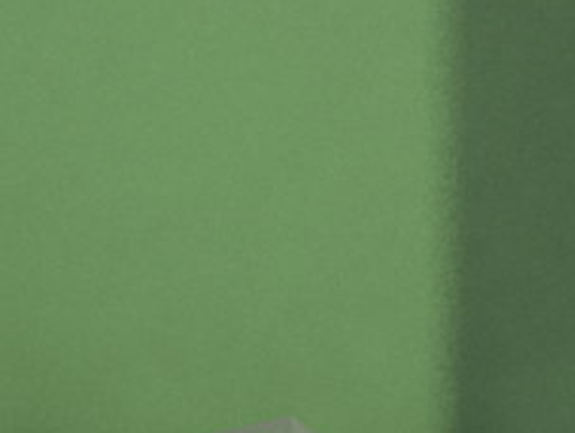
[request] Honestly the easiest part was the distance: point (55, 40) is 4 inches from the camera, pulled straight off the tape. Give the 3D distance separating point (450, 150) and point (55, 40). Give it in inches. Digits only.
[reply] 2
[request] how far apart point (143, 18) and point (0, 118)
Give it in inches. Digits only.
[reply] 1
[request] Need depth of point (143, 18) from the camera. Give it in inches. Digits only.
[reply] 4
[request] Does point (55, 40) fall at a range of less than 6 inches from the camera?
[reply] yes
